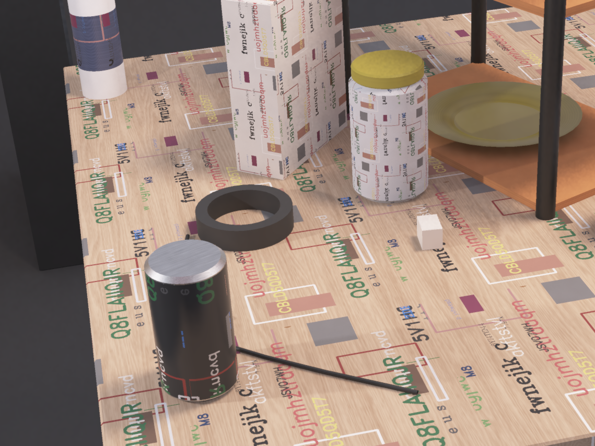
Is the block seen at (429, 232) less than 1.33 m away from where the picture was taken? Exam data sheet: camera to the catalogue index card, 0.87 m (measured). yes
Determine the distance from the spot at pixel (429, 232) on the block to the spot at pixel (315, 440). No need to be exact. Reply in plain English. They're about 0.31 m apart.
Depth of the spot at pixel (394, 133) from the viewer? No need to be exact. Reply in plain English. 1.2 m.
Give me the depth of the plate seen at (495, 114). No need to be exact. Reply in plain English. I'd say 1.4 m.
